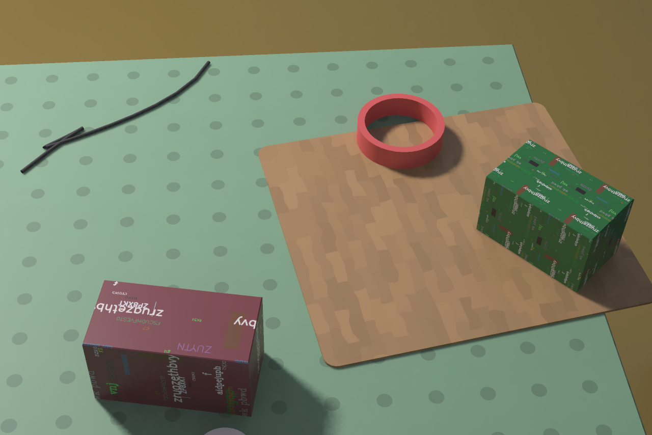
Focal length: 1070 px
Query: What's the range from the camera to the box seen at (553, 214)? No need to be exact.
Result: approx. 38in
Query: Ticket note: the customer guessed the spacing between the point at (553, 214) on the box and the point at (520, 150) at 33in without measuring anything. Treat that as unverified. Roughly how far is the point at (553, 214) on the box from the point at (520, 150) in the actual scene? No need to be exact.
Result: approx. 3in
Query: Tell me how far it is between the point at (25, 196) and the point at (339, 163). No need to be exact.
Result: approx. 13in
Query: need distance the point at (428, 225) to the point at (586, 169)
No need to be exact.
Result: approx. 45in
